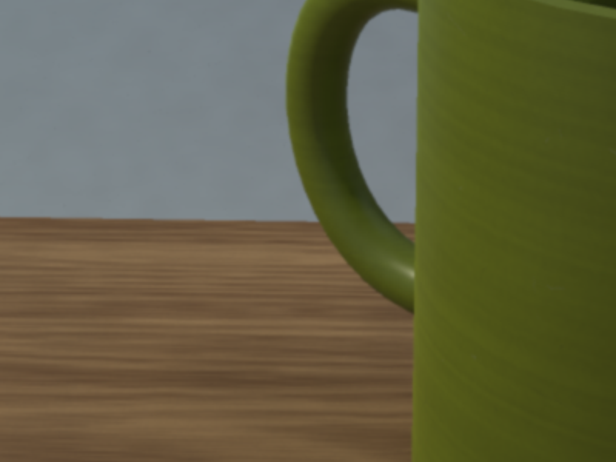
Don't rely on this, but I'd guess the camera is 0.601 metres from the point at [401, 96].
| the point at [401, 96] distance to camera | 3.064 metres |
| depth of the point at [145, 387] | 0.247 metres |
